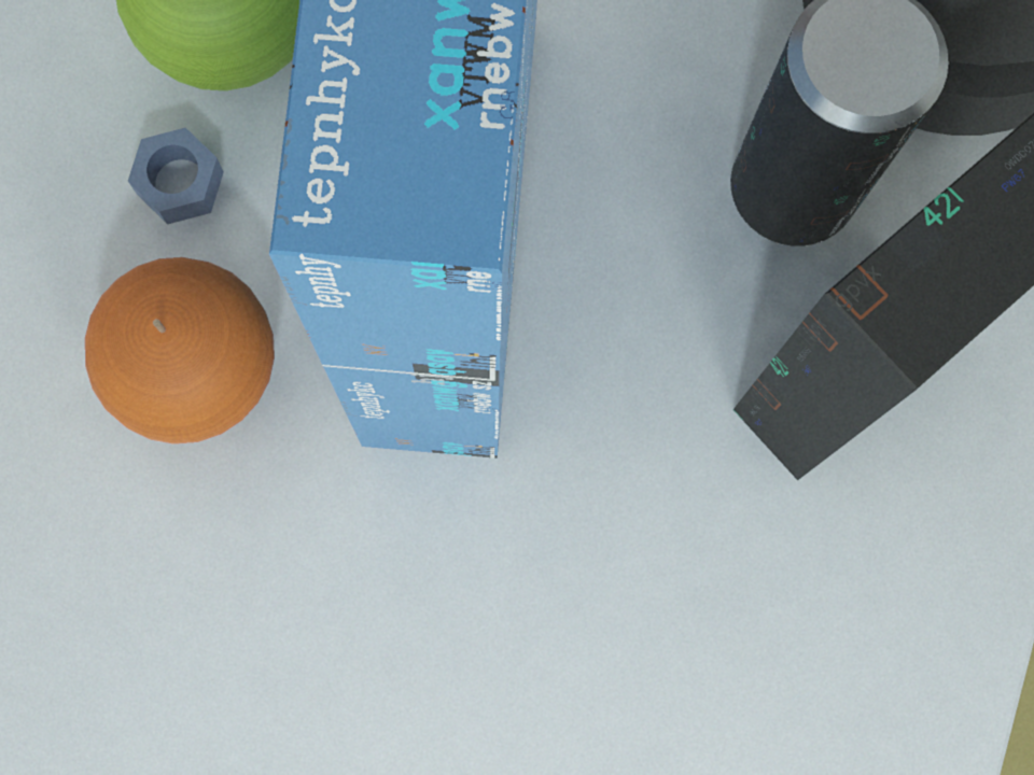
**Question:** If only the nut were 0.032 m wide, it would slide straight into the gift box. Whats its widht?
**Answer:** Around 0.04 m.

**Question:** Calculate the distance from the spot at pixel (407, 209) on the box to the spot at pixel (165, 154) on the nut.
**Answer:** Around 0.3 m.

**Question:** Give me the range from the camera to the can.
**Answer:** Around 0.505 m.

